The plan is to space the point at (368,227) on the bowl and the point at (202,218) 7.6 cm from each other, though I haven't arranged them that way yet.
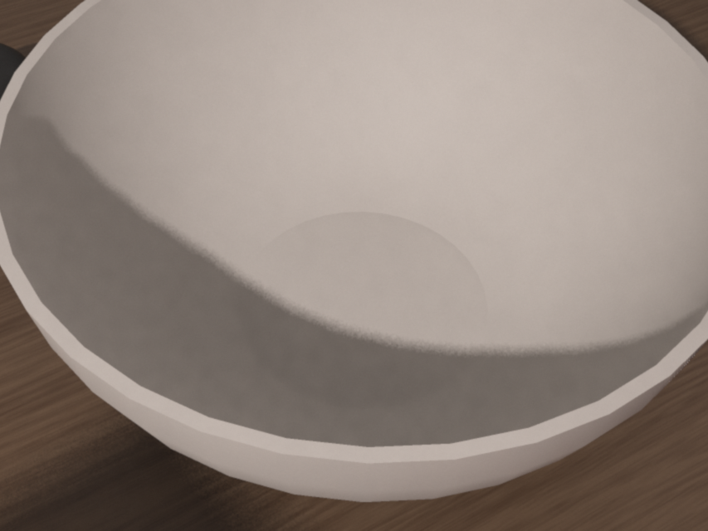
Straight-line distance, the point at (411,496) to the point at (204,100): 13.6 cm.
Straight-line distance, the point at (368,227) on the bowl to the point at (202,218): 4.6 cm.
